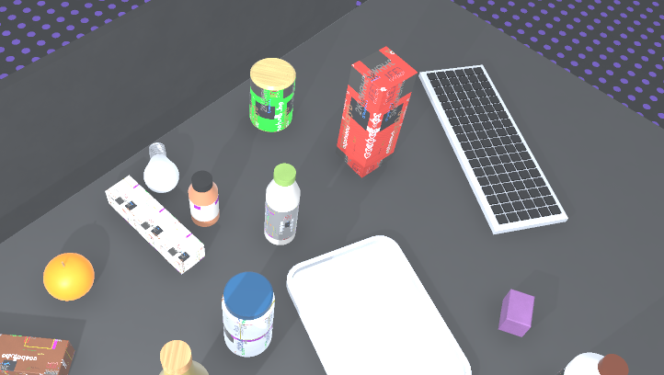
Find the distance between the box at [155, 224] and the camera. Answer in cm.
That's 92.2 centimeters.
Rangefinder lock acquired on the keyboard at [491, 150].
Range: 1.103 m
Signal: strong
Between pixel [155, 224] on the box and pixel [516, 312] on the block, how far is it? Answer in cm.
Straight line: 53 centimeters.
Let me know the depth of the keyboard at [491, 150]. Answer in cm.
According to the information above, 110.3 centimeters.
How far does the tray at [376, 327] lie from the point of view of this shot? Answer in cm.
The depth is 90.3 centimeters.
